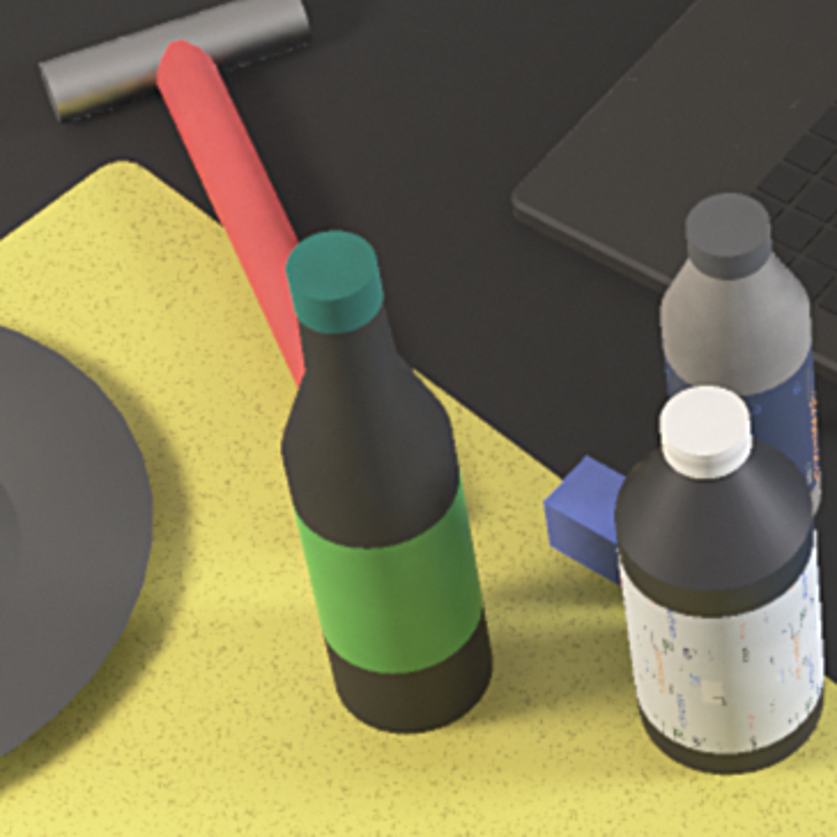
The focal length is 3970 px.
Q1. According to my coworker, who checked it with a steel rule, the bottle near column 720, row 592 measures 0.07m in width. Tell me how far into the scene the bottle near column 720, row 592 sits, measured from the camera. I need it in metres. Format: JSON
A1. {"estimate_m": 1.44}

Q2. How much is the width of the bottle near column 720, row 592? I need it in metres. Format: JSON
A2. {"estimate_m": 0.07}

